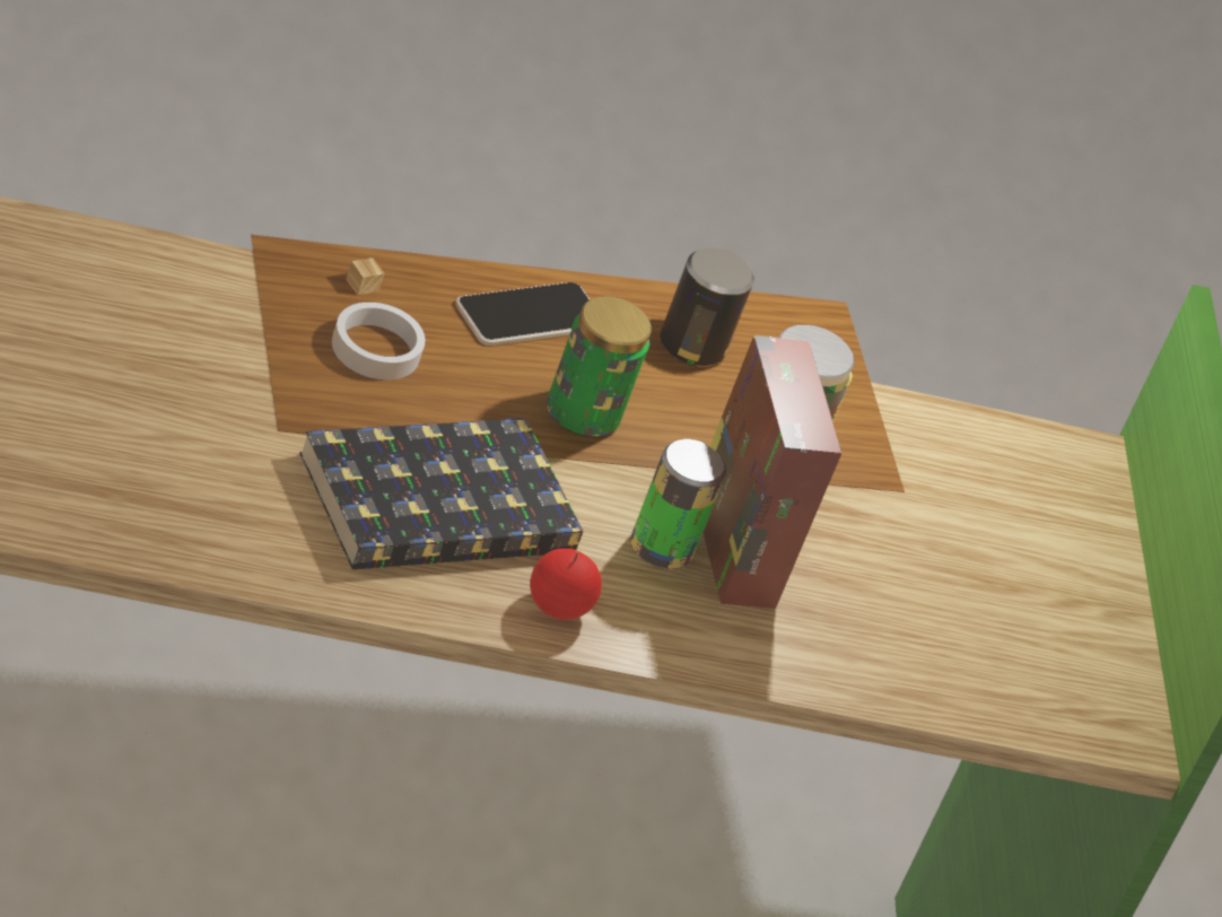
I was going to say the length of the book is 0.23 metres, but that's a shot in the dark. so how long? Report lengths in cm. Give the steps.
Distance from the camera ≈ 372.2 cm
Edge pixels: (321, 501), (558, 482)
Span in the image = √((558 - 321)² + (501 - 482)²) = 238 px
Focal length ≈ 3790 px
True span = distance from the camera × span in the image / focal length = 372.2 × 238 / 3790 = 23.4 cm
